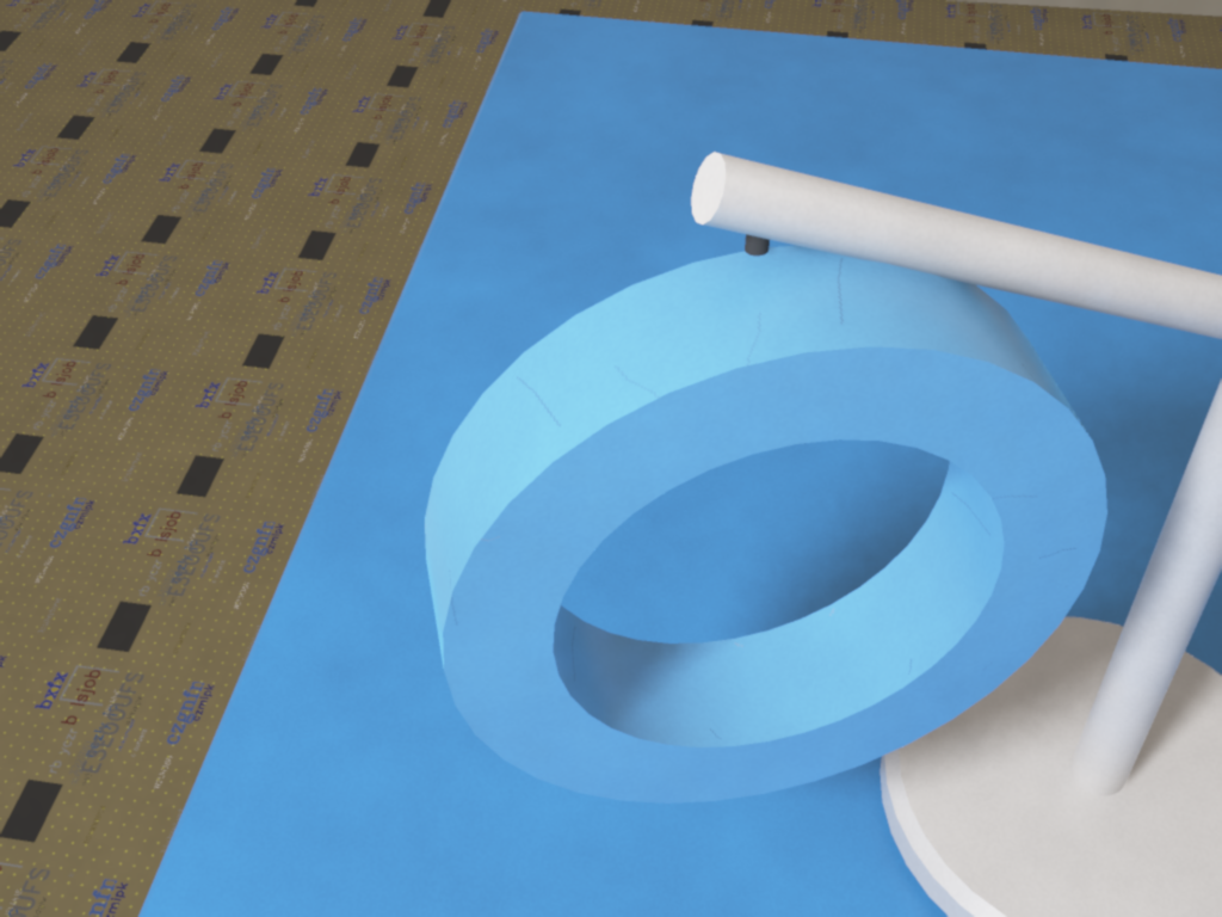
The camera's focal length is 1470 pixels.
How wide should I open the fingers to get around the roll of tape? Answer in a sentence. In reality, the roll of tape is 10.2 cm wide.
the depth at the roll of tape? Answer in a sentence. The roll of tape sits 20.5 cm from the camera.
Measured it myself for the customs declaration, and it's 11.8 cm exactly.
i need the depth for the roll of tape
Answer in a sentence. Measured from the camera, the roll of tape is 11.8 cm away.
